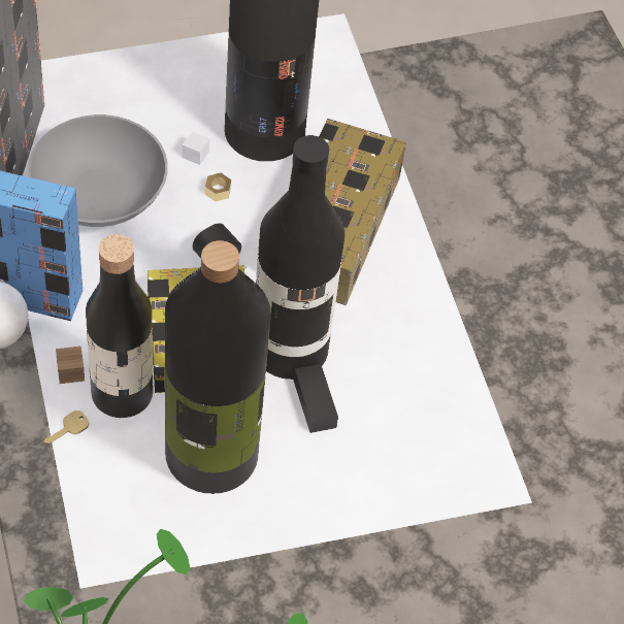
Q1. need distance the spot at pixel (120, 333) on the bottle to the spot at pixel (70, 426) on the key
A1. Around 15 cm.

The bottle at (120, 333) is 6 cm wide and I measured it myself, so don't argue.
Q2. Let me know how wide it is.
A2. It's 6 cm.

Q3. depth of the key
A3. That's 163 cm.

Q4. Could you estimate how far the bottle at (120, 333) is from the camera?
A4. The camera is 152 cm from the bottle at (120, 333).

